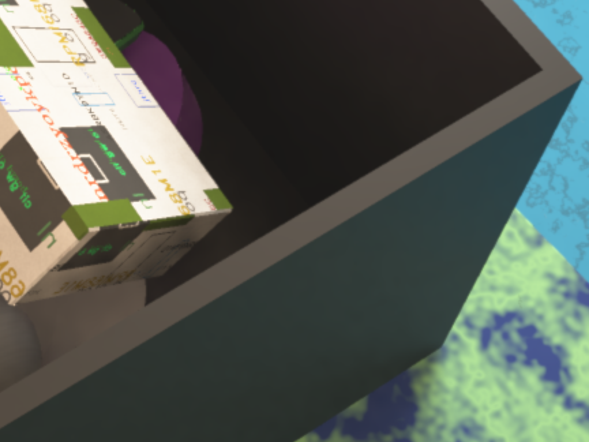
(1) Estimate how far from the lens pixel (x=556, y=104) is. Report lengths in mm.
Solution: 552 millimetres.
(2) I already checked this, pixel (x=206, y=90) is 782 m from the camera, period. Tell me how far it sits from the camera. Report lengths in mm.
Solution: 782 m can't be right. It looks like about 782 millimetres.
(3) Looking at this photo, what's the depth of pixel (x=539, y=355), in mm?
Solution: 744 millimetres.
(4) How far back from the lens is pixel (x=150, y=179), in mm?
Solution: 557 millimetres.
